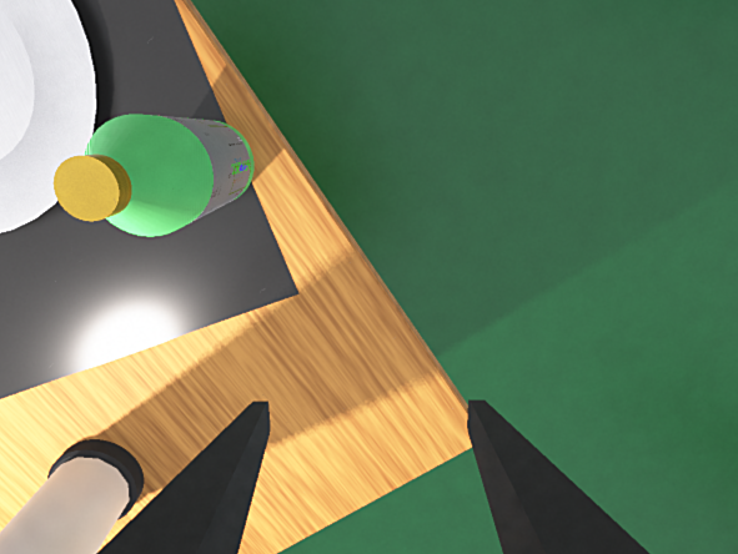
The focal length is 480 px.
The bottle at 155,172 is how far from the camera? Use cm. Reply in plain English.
About 24.9 cm from the camera.
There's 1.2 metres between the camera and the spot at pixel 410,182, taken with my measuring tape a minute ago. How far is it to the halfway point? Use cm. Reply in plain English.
That comes to 60 cm.
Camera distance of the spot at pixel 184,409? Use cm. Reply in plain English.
47.6 cm.
